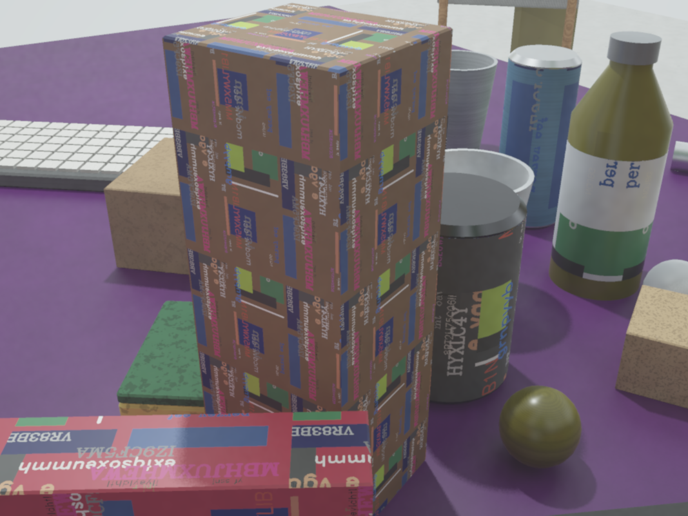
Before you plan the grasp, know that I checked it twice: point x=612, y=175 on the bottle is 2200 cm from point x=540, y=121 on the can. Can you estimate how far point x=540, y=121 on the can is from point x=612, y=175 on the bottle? Roughly 10 cm. The 2200 cm figure must have the wrong number or unit.
